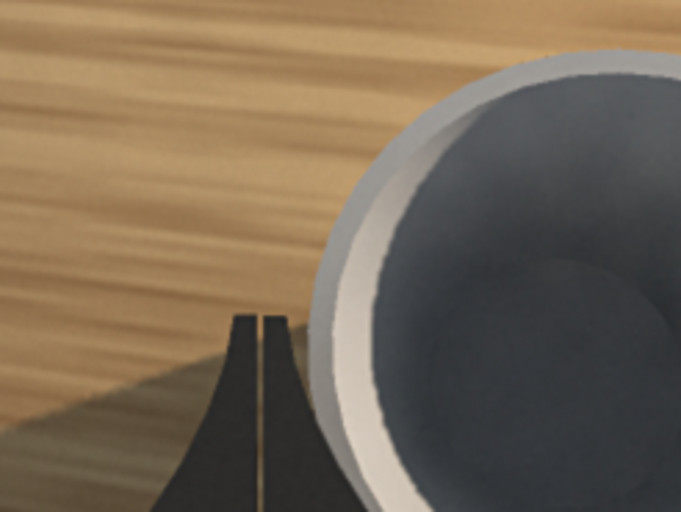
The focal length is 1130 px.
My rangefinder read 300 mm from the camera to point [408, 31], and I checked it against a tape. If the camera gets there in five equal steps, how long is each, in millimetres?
That would be 60 mm.
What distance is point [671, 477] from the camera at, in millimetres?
The camera sees point [671, 477] at a depth of 261 mm.
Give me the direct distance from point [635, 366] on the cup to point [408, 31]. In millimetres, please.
Measured in 3D, the distance from point [635, 366] on the cup to point [408, 31] is 102 mm.
